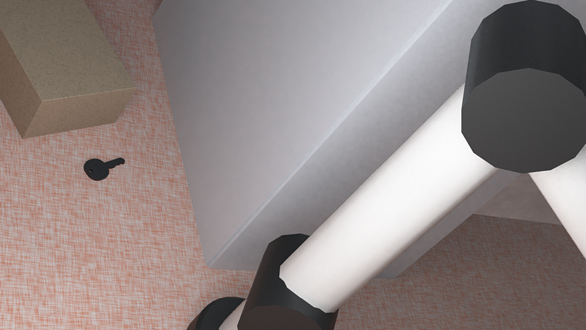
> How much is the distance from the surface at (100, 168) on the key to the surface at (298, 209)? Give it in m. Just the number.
0.223
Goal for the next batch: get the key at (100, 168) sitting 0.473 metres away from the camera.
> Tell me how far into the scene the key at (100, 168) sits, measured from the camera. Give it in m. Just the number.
0.902
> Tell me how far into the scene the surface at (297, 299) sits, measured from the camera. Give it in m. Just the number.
0.717
